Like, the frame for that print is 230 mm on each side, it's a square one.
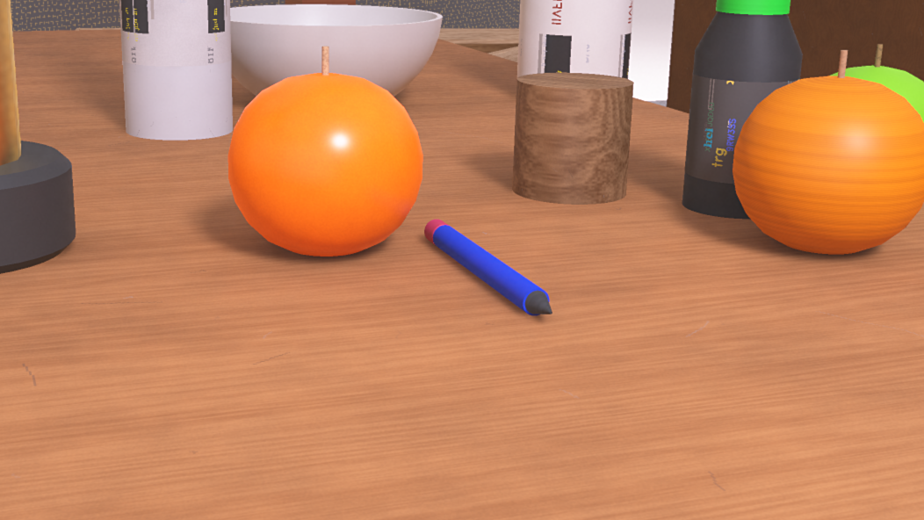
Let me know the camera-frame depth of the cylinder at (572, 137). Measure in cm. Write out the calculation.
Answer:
True size ~ 5.0 cm
Edges: (515, 136), (629, 141)
Apparent size = sqrt((629 - 515)**2 + (141 - 136)**2) = 114 px
Focal length ~ 1250 px
Distance = focal length * true size / apparent size = 1250 * 5.0 / 114 = 54.8 cm
